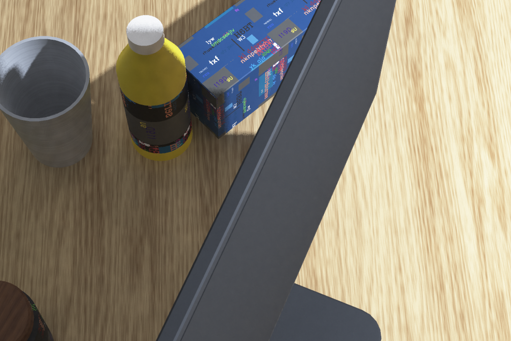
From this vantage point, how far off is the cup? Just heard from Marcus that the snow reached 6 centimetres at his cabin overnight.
approximately 93 centimetres
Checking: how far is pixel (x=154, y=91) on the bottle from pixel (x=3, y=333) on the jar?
approximately 23 centimetres
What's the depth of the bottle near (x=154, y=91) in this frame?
approximately 84 centimetres
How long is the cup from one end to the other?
approximately 12 centimetres
